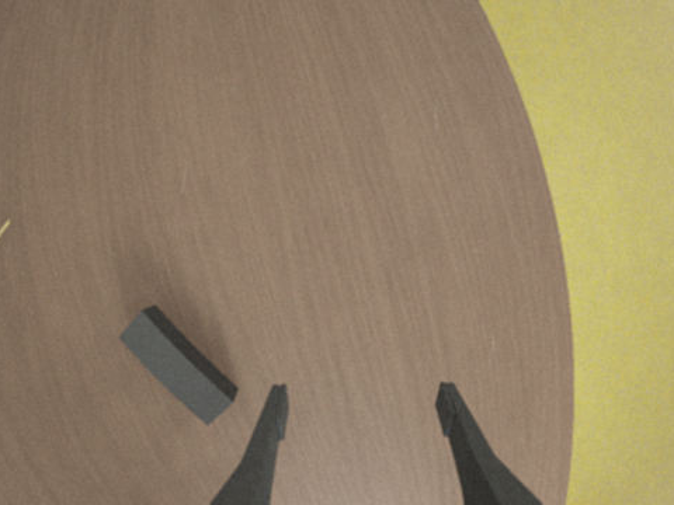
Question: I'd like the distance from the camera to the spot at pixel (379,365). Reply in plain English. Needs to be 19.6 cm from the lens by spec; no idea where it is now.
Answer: It's about 22.5 cm away.

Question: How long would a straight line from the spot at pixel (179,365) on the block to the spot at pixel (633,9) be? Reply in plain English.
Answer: 248.2 cm or so.

